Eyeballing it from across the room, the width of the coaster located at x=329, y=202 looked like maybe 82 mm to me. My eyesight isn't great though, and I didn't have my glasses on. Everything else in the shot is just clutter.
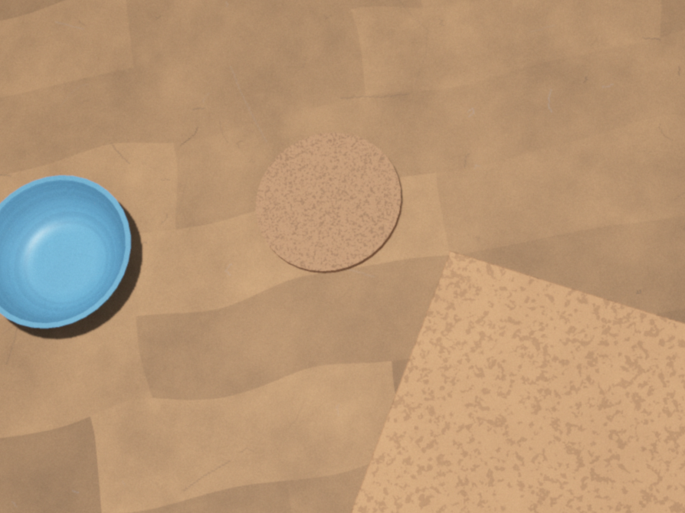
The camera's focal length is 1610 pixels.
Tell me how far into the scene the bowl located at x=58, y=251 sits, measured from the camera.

Roughly 947 mm from the viewpoint.

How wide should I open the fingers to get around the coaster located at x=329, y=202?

My estimate is 85 mm.

